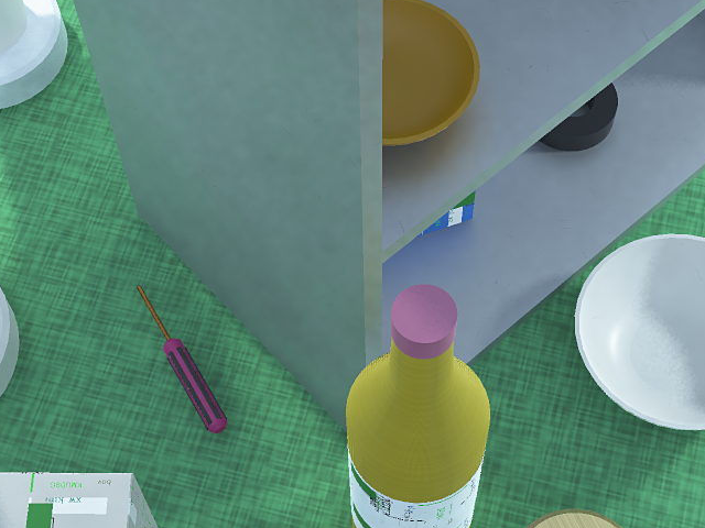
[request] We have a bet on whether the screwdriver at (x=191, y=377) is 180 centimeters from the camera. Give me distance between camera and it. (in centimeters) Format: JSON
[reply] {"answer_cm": 92.5}
